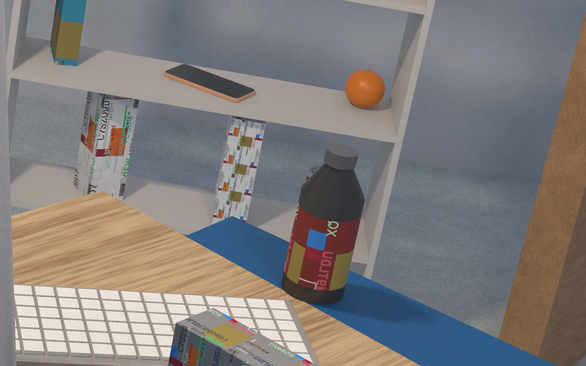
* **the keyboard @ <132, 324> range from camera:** 1.47 m
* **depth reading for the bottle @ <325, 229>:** 1.57 m
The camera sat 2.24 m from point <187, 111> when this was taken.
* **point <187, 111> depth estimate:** 2.24 m
